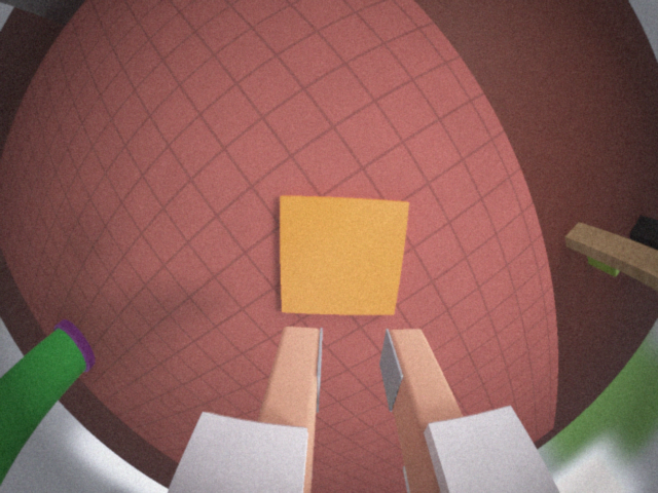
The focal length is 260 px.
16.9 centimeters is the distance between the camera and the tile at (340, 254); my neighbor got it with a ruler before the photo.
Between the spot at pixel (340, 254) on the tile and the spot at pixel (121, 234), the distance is 18.5 centimeters.
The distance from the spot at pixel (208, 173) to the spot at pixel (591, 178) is 161.9 centimeters.
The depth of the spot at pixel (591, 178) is 79.3 centimeters.
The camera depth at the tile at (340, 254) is 16.9 centimeters.
